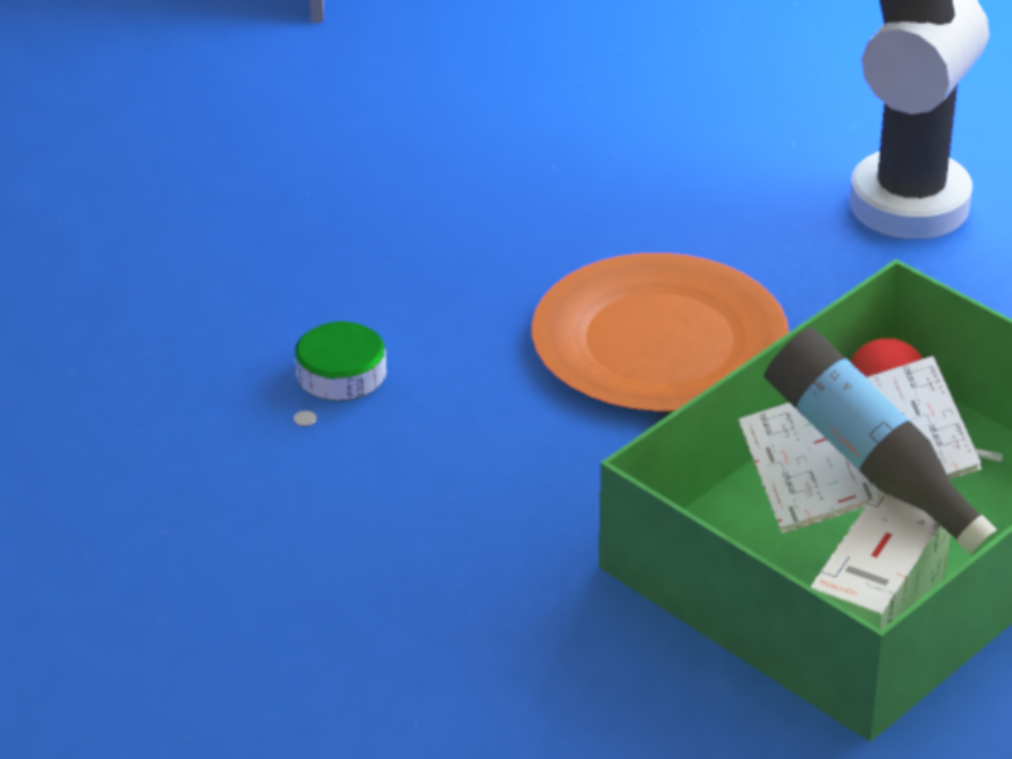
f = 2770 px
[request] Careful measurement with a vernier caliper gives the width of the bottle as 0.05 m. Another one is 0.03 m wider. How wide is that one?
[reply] Going by the figure you gave, it's 0.08 m.
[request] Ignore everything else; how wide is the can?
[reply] 0.07 m
